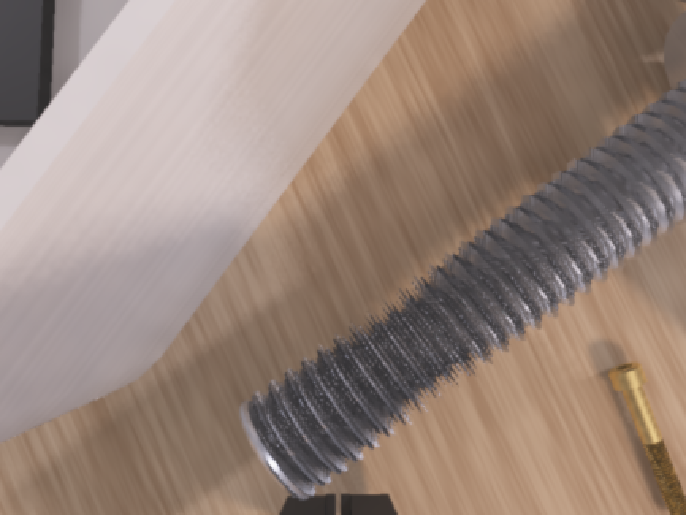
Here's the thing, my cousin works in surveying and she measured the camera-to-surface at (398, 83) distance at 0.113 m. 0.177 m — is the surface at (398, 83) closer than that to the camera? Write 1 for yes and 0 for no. 1
